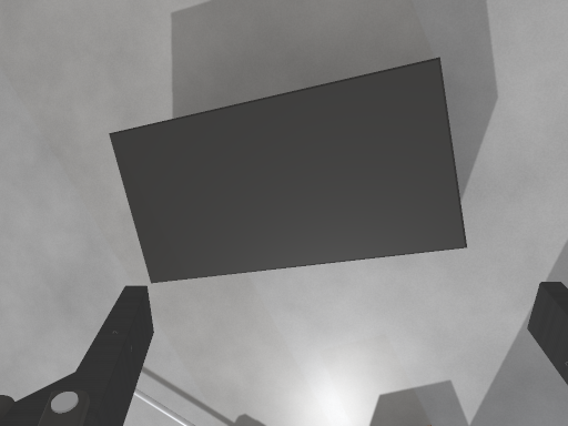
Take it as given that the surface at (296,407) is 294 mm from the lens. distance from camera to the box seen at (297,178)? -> It's 196 mm away.
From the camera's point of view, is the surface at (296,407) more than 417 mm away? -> no
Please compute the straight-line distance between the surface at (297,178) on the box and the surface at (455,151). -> I get 86 mm.
